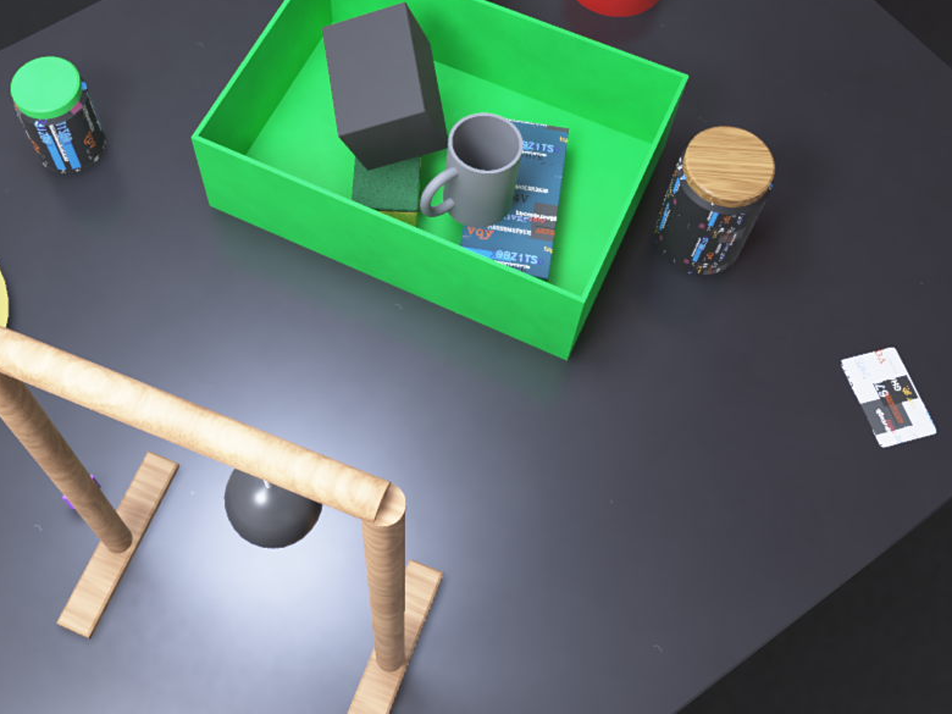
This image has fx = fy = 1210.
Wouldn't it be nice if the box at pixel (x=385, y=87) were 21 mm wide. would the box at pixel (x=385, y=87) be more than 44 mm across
yep
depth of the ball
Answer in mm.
about 666 mm
